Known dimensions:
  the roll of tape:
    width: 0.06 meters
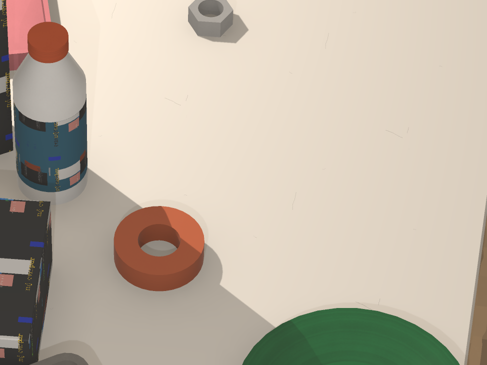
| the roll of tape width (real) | 0.06 meters |
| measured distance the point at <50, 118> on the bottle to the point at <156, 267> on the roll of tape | 0.12 meters |
